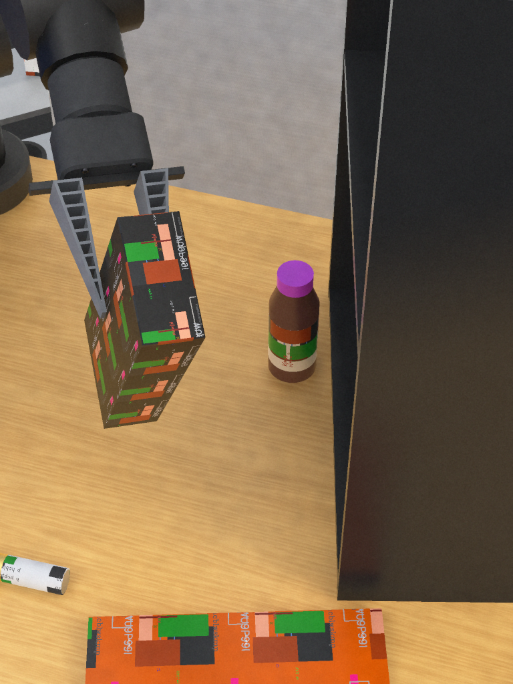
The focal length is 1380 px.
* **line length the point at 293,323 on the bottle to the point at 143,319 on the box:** 32.6 cm
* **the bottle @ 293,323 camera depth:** 113.5 cm
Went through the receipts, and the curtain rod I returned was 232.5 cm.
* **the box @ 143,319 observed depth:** 82.4 cm
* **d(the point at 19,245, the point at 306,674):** 52.3 cm
